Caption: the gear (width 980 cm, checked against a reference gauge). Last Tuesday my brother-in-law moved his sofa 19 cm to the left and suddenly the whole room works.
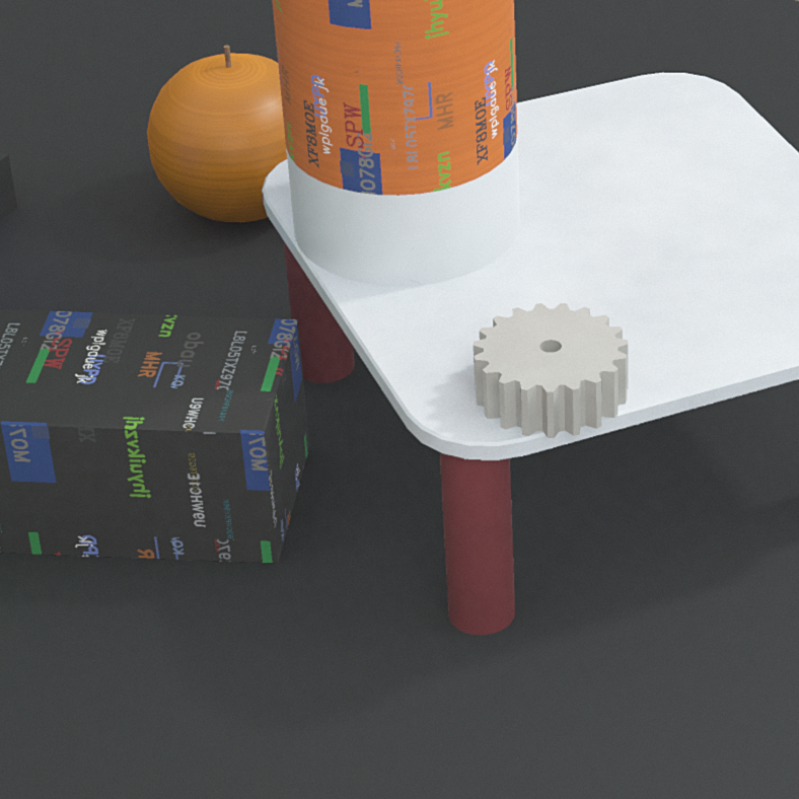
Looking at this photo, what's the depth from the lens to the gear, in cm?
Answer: 85.3 cm.
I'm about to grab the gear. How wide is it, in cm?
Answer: Roughly 5.4 cm. The 980 cm figure must have the wrong number or unit.
